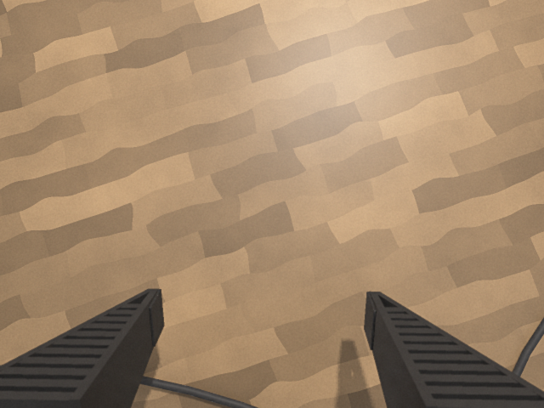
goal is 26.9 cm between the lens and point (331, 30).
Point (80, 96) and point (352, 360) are 18.6 cm apart.
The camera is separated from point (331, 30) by 22.2 cm.
